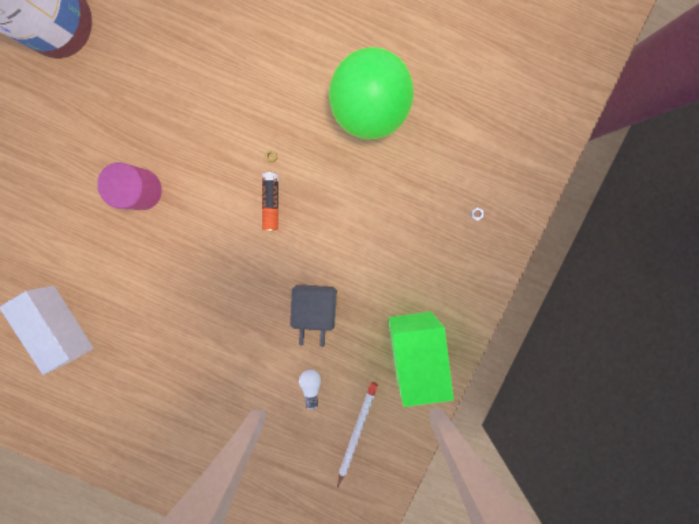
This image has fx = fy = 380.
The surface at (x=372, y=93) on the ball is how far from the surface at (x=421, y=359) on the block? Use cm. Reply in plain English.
The straight-line distance between the surface at (x=421, y=359) on the block and the surface at (x=372, y=93) on the ball is 20 cm.
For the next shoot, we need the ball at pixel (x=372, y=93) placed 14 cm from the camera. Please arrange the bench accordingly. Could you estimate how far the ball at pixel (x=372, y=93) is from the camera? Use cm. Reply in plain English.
The range from the camera to the ball at pixel (x=372, y=93) is 27 cm.
